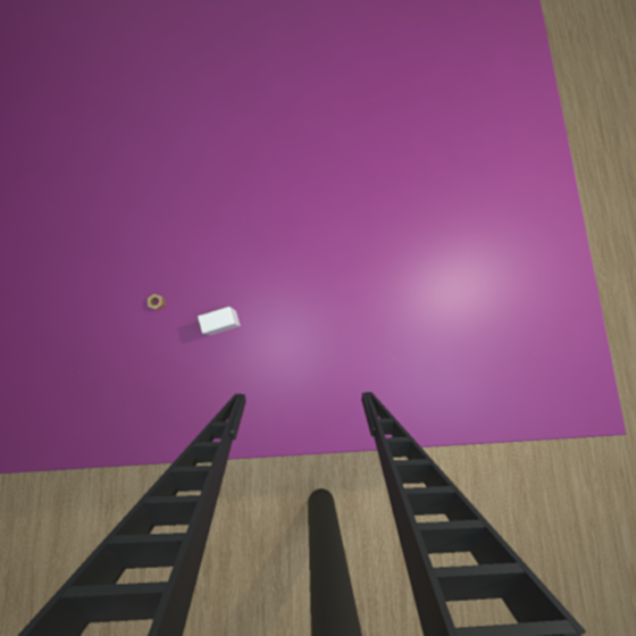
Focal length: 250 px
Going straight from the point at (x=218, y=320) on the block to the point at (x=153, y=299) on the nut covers 95 millimetres.
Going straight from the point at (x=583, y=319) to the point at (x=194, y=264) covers 513 millimetres.
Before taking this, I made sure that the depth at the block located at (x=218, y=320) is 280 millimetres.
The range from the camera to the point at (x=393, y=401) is 307 millimetres.
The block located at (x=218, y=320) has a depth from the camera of 280 millimetres.
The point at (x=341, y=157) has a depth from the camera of 351 millimetres.
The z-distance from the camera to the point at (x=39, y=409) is 284 millimetres.
